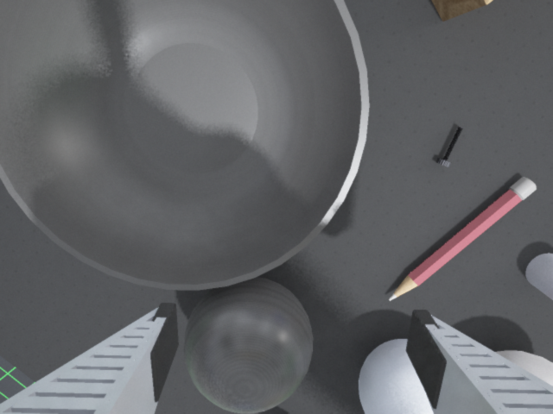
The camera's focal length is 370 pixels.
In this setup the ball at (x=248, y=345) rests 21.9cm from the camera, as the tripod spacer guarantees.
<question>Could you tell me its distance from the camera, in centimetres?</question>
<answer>21.9</answer>
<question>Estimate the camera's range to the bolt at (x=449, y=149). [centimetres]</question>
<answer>26.2</answer>
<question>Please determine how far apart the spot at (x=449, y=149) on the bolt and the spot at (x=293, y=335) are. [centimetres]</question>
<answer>16.6</answer>
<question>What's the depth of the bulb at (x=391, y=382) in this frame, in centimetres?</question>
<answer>26.1</answer>
